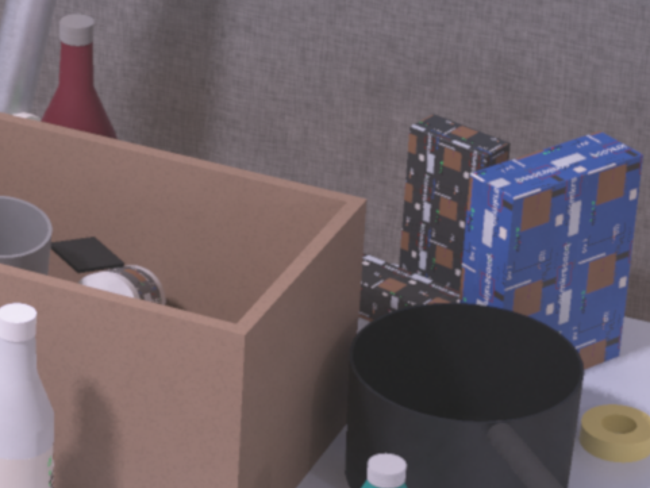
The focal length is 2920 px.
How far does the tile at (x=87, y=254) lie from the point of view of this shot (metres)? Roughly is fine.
Roughly 2.5 m.
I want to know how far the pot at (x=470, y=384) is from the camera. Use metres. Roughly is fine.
2.6 m, roughly.
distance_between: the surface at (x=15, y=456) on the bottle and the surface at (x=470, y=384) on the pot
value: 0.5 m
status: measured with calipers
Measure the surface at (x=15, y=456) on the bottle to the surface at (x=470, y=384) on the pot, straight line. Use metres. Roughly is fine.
It comes to 0.5 m.
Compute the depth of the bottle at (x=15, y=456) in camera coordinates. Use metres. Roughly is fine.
The camera is 2.4 m from the bottle at (x=15, y=456).
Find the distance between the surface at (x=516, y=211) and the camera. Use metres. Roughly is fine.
2.7 m from the camera.
